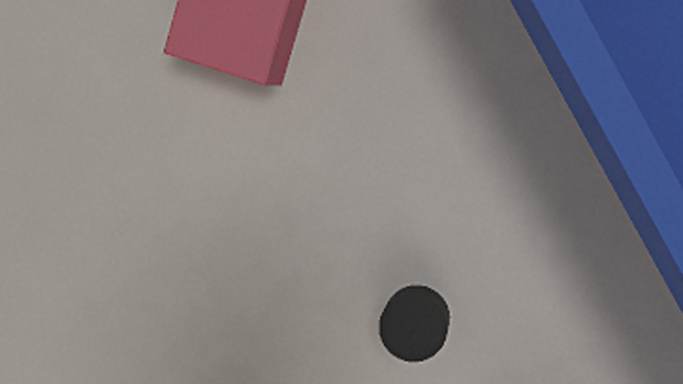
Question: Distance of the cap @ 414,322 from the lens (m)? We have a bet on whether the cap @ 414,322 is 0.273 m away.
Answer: 0.239 m

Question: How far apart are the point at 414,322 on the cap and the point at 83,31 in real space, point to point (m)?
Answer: 0.125 m

